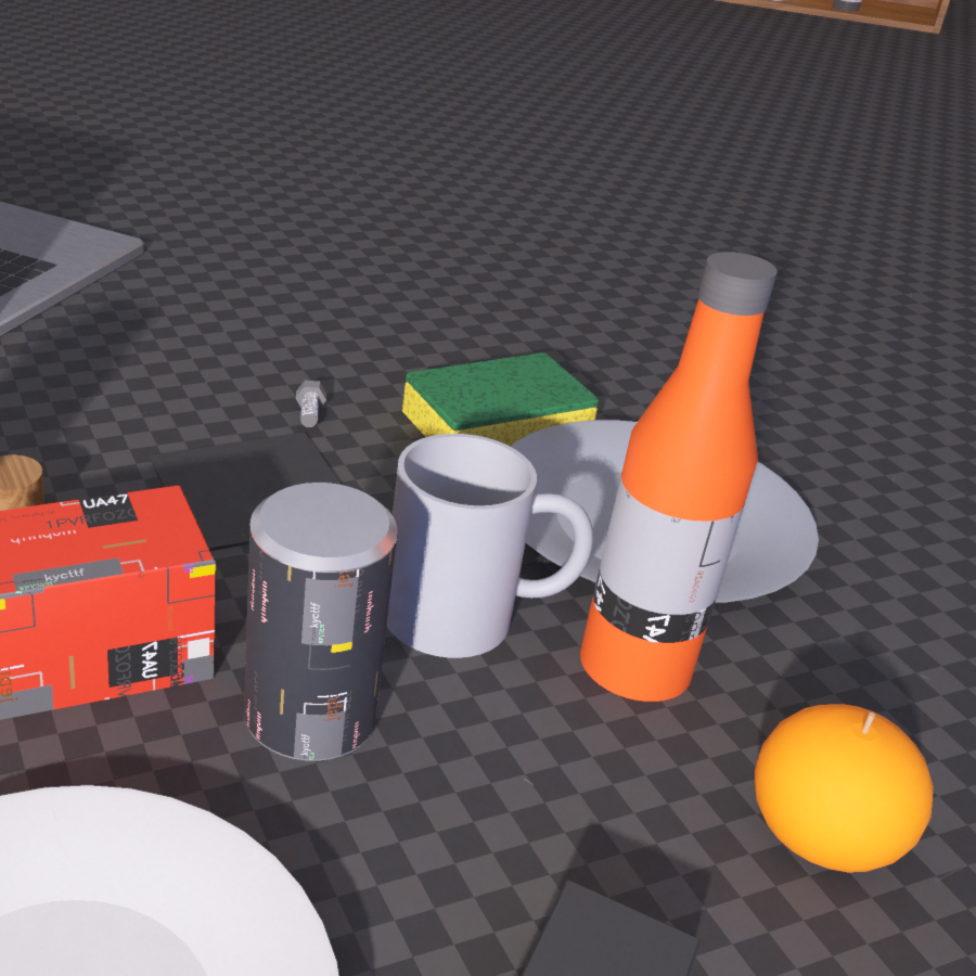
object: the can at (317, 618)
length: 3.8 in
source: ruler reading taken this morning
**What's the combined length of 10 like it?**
38 in

